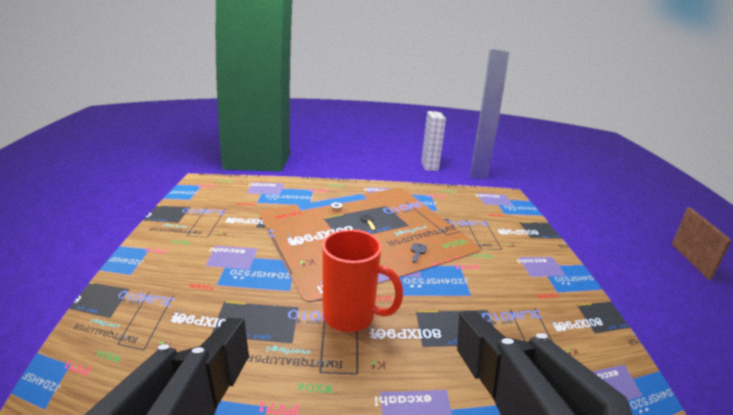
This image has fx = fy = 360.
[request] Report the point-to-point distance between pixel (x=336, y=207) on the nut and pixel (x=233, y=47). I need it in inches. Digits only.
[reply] 74.2
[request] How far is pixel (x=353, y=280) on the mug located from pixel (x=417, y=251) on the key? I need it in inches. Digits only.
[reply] 9
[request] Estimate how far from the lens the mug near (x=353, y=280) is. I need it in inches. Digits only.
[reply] 15.9
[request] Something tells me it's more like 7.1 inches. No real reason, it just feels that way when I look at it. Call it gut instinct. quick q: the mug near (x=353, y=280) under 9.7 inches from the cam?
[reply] no
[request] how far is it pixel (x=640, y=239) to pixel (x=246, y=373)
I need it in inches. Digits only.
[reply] 100.1
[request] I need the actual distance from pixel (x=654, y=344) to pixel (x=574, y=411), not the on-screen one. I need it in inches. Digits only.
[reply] 65.8
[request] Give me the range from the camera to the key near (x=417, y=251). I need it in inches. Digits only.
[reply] 24
